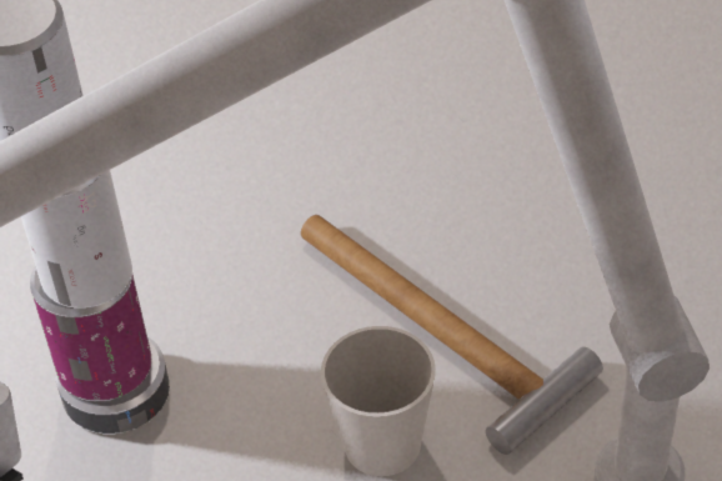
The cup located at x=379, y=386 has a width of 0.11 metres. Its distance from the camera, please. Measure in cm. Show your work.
Actual span = 11.0 cm (as stated)
Opposite edges: (333, 416), (433, 383)
Span in the image = √((433 - 333)² + (416 - 383)²) = 105 px
Focal length ≈ 1660 px
Distance from the camera = focal length · actual span / span in the image = 1660 · 11.0 / 105 = 173.9 cm
